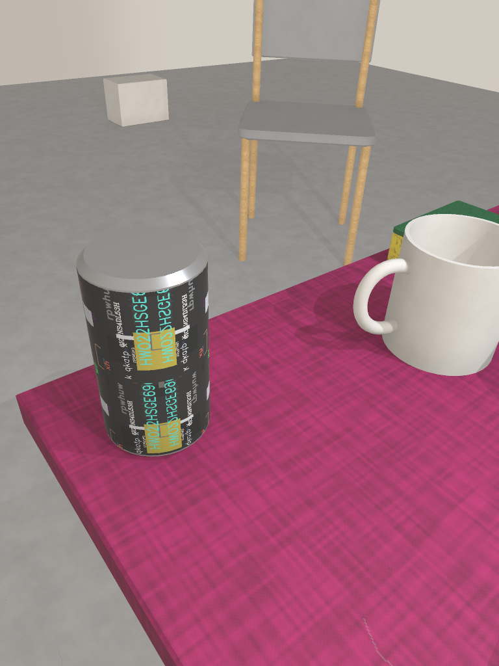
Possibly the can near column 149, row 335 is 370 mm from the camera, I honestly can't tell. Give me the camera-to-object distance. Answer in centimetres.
That's 25.8 centimetres.
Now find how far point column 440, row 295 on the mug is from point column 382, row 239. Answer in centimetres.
They're about 181.3 centimetres apart.
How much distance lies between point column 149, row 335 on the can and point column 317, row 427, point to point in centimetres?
The distance is about 13.7 centimetres.
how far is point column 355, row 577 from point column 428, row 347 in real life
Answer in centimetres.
Around 17.9 centimetres.
